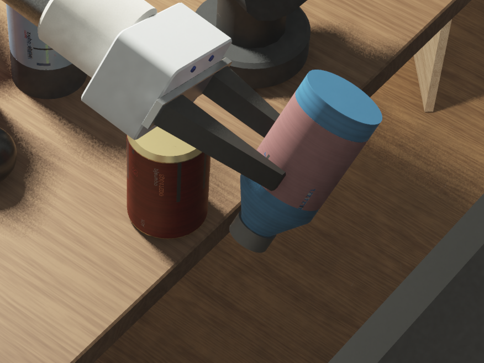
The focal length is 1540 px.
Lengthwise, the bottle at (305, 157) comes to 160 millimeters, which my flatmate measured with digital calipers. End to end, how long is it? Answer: 160 millimeters end to end.
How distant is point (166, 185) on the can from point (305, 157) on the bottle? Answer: It comes to 420 millimeters.
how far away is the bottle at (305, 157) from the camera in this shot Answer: 1209 millimeters from the camera.
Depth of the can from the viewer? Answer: Depth: 1618 millimeters.
